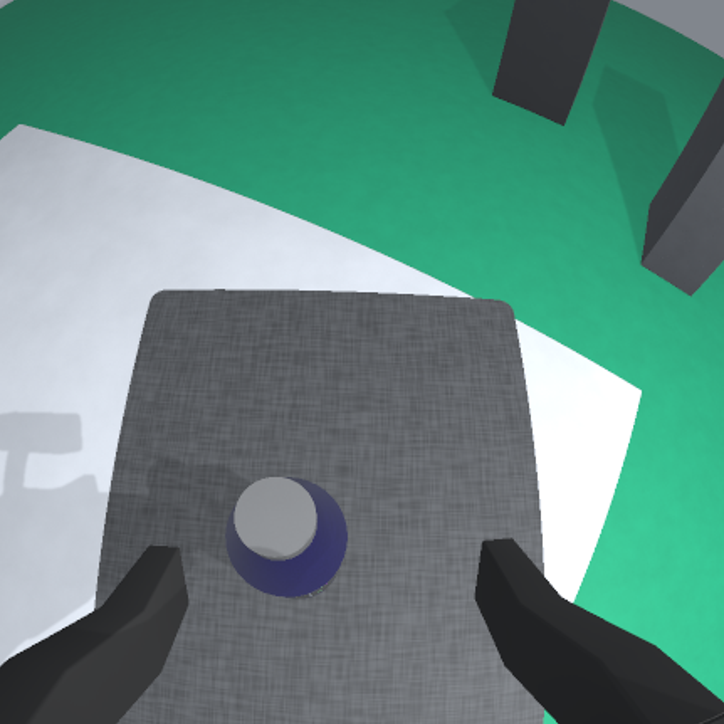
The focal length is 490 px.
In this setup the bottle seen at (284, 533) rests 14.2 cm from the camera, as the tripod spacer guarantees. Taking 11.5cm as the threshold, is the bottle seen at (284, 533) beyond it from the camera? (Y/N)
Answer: Y.
